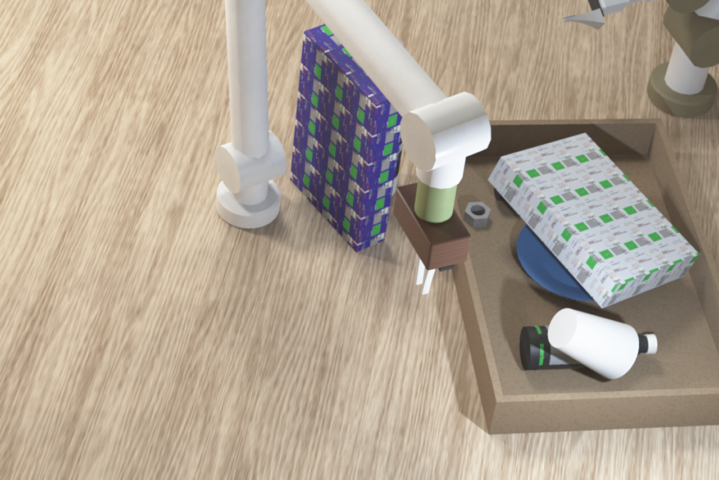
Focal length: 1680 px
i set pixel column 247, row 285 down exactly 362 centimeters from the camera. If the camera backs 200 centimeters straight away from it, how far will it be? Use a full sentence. That comes to 562 centimeters.
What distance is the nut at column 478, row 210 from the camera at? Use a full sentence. The nut at column 478, row 210 is at a depth of 383 centimeters.
